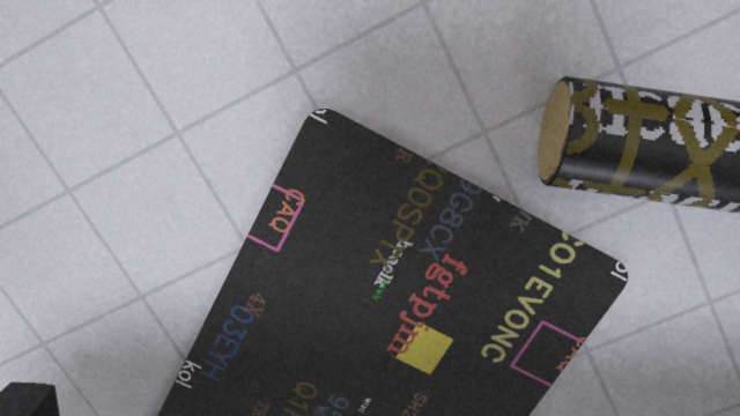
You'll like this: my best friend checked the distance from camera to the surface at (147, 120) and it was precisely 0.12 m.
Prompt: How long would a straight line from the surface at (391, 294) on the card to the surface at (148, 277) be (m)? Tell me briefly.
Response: 0.049 m

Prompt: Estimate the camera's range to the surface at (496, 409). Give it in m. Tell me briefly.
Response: 0.136 m from the camera.

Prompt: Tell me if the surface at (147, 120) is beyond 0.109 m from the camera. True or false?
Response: true

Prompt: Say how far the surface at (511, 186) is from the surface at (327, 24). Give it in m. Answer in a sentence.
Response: I get 0.044 m.

